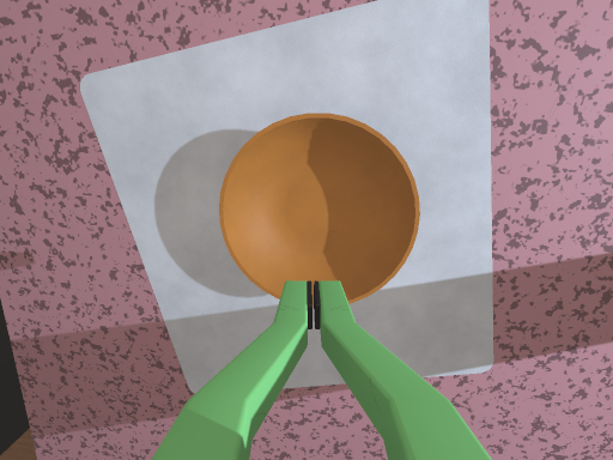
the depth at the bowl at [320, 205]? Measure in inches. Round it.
10

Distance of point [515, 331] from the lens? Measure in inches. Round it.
11

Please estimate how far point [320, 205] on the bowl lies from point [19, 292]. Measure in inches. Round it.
13

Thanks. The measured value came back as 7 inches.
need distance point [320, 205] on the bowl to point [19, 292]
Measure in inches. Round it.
7

